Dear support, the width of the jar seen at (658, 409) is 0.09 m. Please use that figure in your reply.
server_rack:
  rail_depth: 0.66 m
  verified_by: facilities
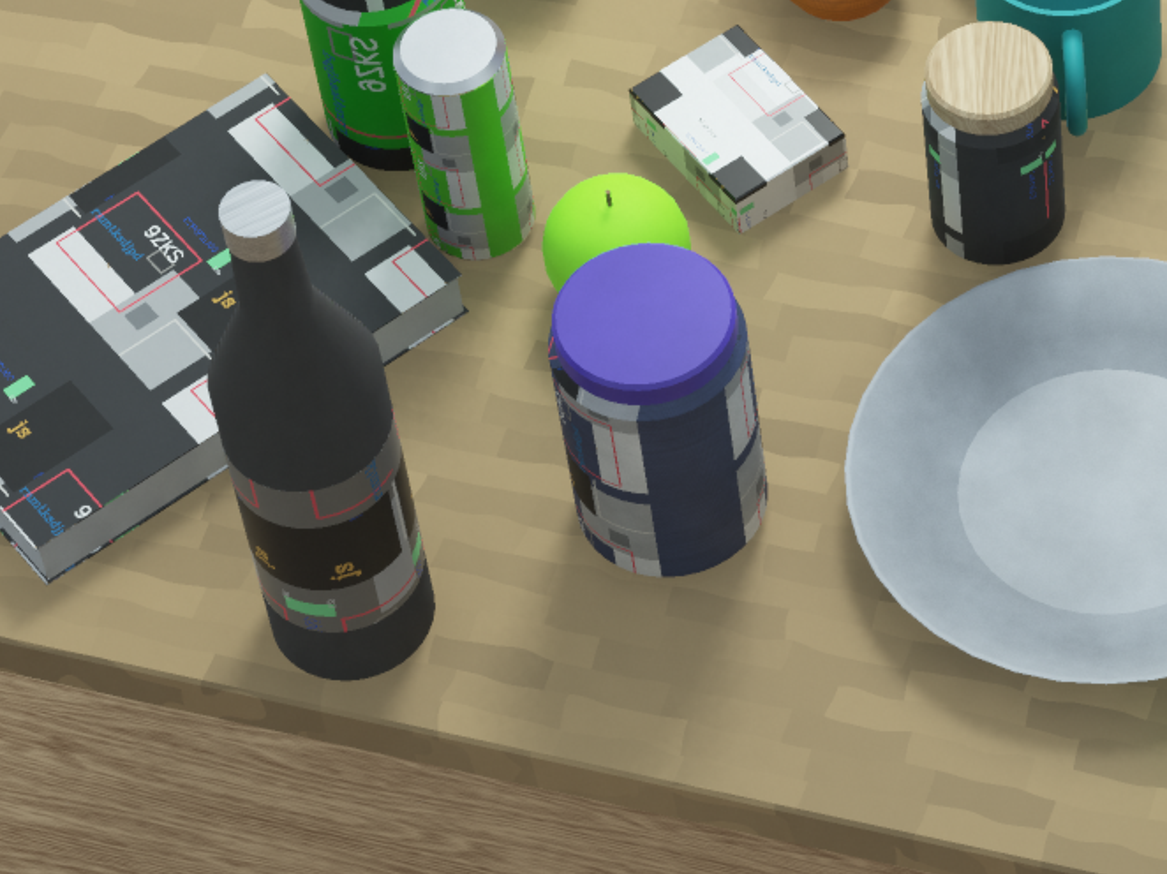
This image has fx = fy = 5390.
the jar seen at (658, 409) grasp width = 0.09 m
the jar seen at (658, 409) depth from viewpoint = 2.45 m
